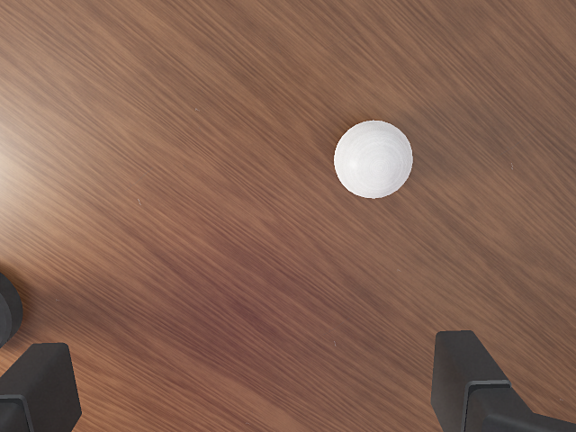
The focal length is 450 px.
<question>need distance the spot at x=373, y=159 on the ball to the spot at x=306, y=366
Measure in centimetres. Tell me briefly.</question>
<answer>Just about 22 centimeters.</answer>
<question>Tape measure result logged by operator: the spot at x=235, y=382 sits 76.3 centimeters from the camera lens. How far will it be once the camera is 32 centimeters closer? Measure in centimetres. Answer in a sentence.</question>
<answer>That comes to 44.3 centimeters.</answer>
